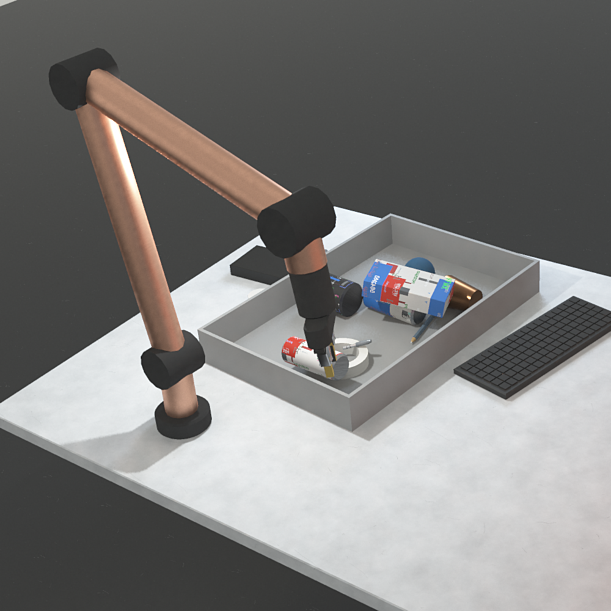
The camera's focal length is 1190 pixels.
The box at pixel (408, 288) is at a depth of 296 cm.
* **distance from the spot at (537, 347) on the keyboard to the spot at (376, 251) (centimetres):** 68
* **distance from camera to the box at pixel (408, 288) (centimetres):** 296
